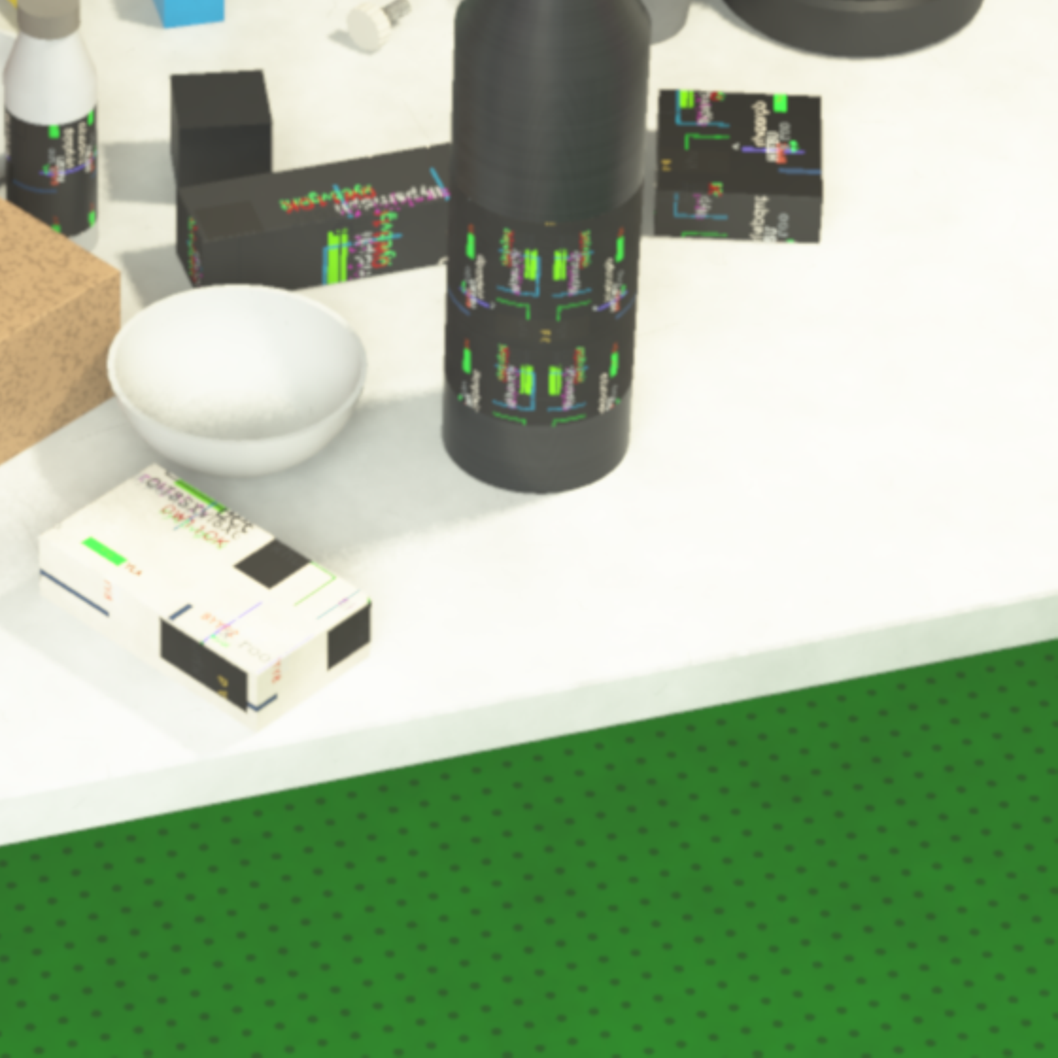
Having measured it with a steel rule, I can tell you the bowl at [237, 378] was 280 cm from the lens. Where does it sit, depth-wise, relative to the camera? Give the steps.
Distance = 280.0 cm, as given
So the depth is 280.0 cm.
